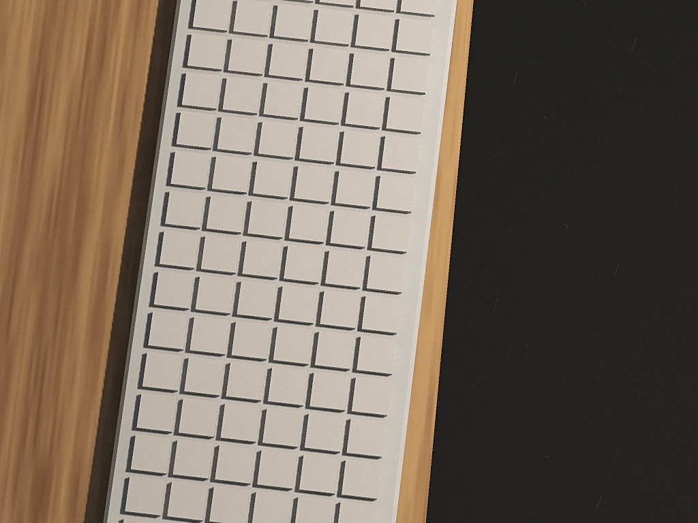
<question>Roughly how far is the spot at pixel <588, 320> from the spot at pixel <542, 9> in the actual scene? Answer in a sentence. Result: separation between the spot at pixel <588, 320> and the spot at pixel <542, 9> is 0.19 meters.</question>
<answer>The spot at pixel <588, 320> and the spot at pixel <542, 9> are 0.19 meters apart.</answer>
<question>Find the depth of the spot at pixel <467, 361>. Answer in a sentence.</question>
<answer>Along the camera's viewing axis, the spot at pixel <467, 361> is 1.54 meters out.</answer>
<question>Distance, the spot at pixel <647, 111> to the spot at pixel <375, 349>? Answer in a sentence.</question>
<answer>A straight line from the spot at pixel <647, 111> to the spot at pixel <375, 349> would be 0.7 meters long.</answer>
